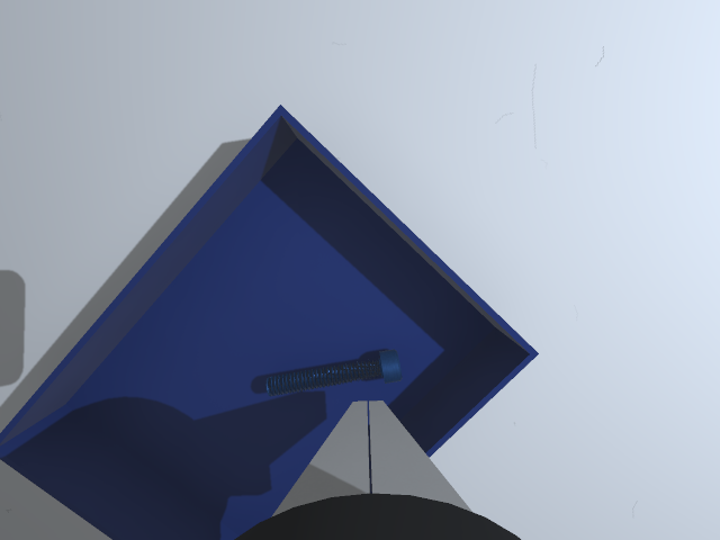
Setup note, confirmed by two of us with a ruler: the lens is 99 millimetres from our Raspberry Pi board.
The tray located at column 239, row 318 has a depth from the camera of 170 millimetres.
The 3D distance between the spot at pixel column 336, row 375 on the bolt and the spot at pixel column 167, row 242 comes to 95 millimetres.
